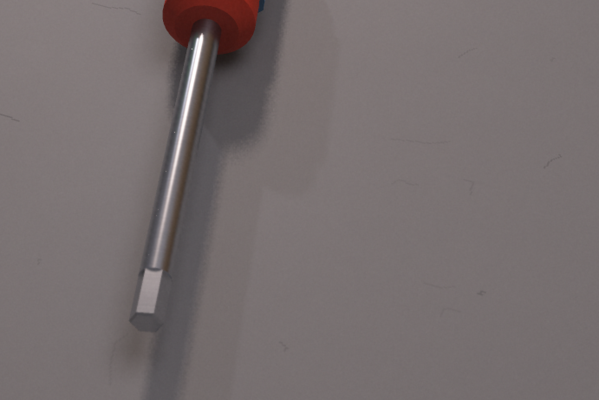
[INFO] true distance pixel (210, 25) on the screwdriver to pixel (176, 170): 40 mm
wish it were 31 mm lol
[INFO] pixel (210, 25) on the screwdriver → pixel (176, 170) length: 40 mm
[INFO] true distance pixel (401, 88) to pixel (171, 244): 69 mm
